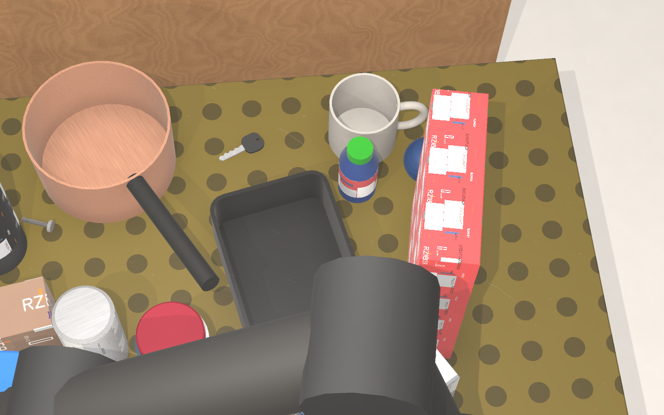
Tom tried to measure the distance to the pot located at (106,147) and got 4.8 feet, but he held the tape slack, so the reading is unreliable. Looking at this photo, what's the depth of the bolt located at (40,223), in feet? around 4.9 feet
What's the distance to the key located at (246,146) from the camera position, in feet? around 5.1 feet
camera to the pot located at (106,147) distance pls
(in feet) around 5 feet
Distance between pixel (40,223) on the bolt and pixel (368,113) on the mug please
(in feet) around 1.4 feet
